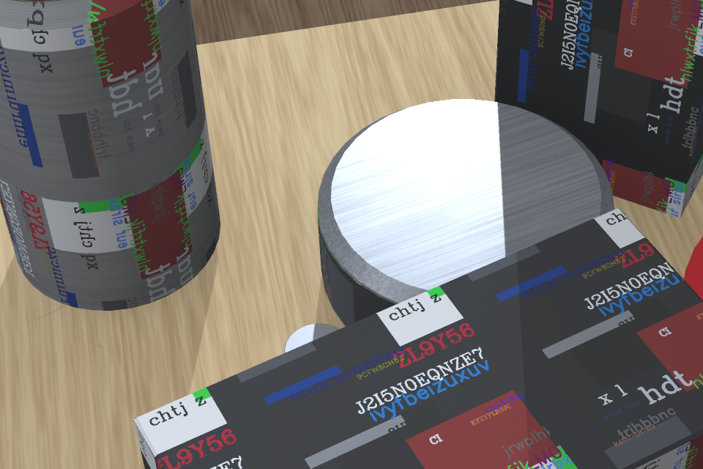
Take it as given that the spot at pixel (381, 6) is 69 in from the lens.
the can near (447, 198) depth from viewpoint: 15.2 in.
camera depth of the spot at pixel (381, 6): 69 in.
